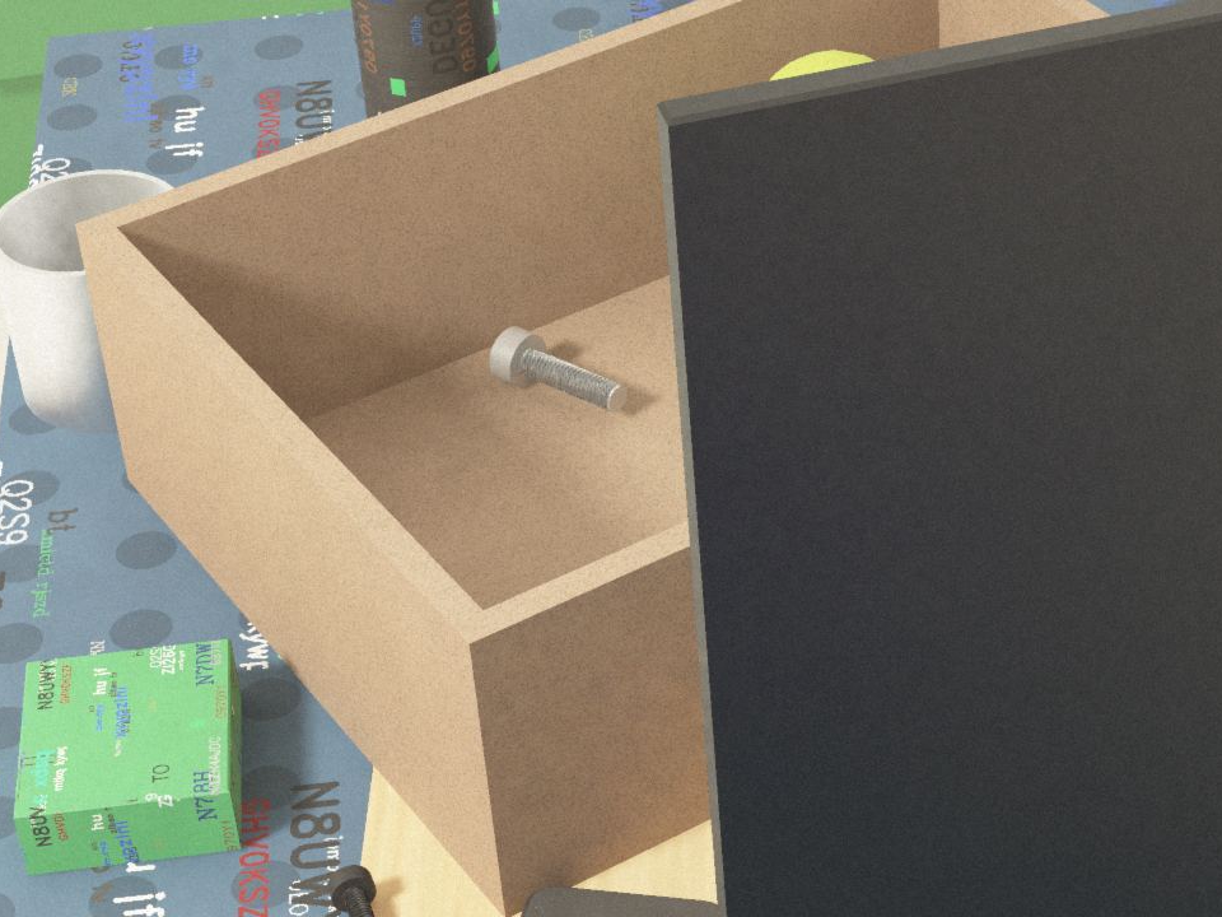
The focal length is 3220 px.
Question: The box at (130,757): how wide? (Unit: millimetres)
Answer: 75 mm

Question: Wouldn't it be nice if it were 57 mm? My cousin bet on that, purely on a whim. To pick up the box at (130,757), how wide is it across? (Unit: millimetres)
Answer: 75 mm

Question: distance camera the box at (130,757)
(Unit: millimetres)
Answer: 1102 mm

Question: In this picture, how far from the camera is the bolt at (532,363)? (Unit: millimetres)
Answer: 1294 mm

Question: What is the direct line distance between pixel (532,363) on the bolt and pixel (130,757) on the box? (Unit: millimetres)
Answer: 267 mm

